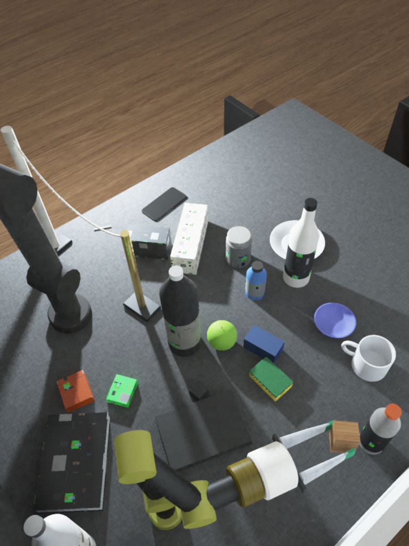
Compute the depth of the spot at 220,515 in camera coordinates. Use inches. 41 inches.
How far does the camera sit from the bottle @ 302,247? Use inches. 50 inches.
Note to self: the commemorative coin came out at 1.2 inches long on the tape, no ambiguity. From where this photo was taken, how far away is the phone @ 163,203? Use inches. 63 inches.
